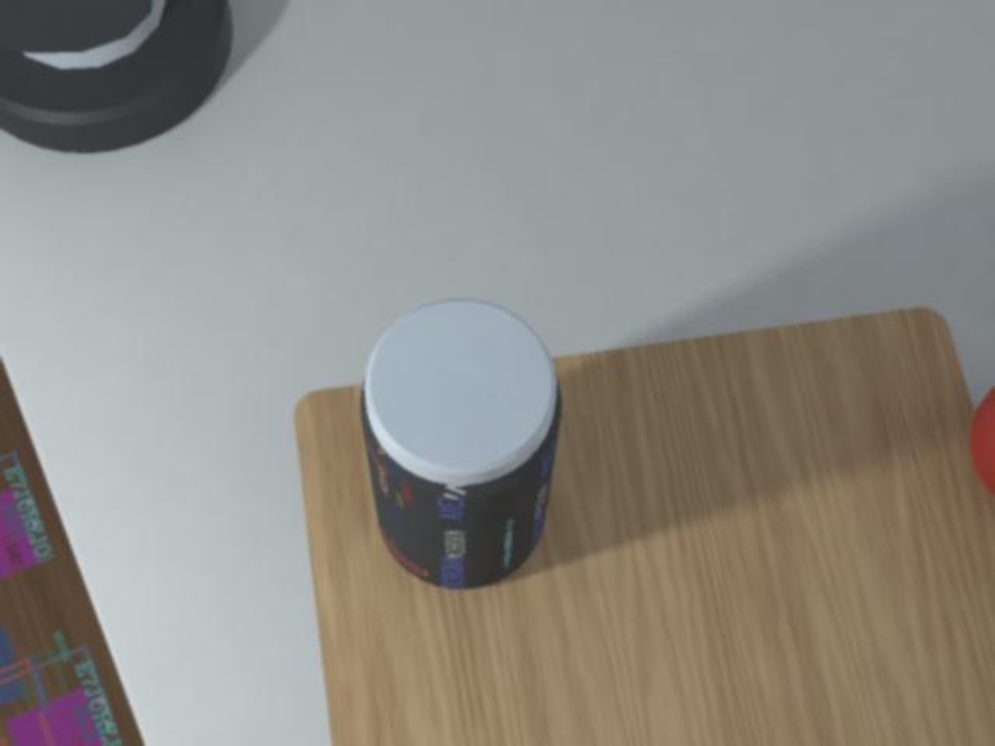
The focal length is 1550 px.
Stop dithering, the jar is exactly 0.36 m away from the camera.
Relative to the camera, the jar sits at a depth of 0.36 m.
